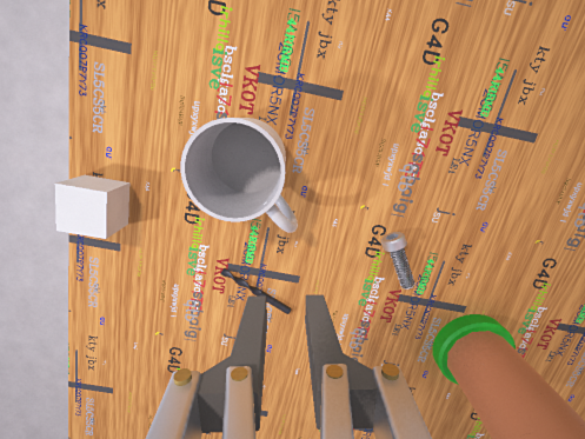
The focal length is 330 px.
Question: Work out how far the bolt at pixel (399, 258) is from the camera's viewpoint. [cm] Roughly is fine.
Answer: 34 cm

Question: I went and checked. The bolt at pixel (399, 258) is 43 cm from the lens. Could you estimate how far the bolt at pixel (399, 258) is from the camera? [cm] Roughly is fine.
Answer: 43 cm

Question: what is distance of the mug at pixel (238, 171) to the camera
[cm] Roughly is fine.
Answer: 41 cm

